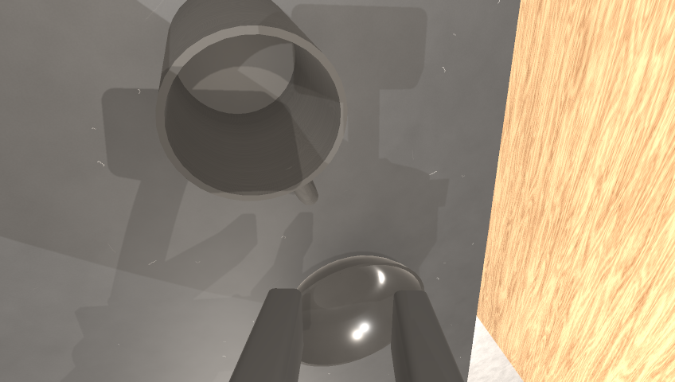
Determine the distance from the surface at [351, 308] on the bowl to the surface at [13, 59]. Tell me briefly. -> Somewhere around 33.1 cm.
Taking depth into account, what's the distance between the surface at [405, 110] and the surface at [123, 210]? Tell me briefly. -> About 21.2 cm apart.
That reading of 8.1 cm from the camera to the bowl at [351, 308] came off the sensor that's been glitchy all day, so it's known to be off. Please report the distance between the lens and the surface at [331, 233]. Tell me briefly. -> 33.6 cm or so.
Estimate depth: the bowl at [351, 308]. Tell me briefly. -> Somewhere near 40 cm.
